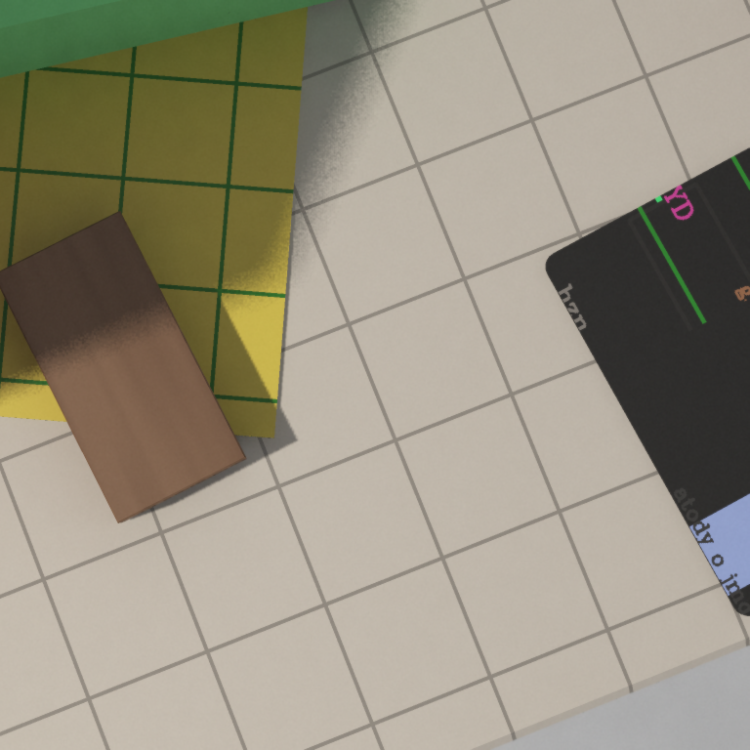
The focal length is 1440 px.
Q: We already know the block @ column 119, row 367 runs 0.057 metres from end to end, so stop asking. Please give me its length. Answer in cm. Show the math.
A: Real size ≈ 5.7 cm (as stated)
There's nothing to calculate: the length is 5.7 cm.
